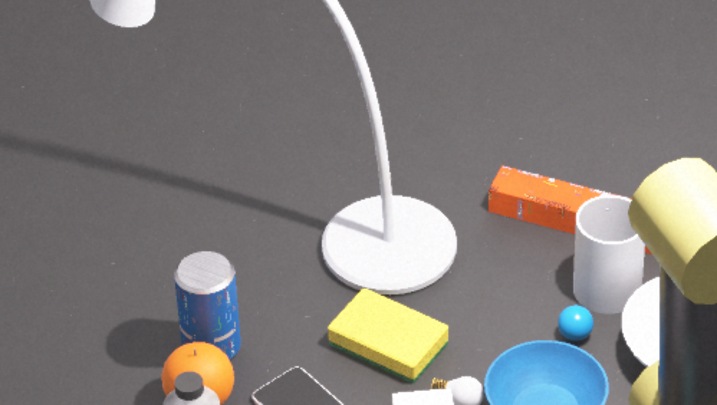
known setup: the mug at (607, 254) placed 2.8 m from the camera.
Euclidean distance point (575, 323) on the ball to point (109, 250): 0.6 m.
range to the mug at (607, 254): 2.8 m.
